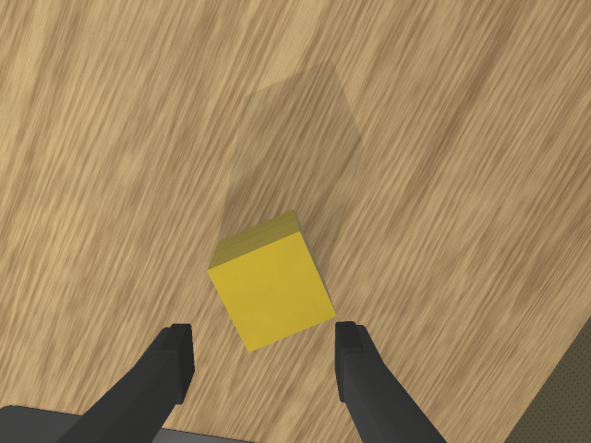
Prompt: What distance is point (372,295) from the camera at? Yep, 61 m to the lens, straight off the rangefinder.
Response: About 0.29 m, going by the photo. Is 61 m a typo?

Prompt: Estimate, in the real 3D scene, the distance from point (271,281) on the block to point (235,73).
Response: 0.123 m

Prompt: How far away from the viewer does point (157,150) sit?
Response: 0.257 m

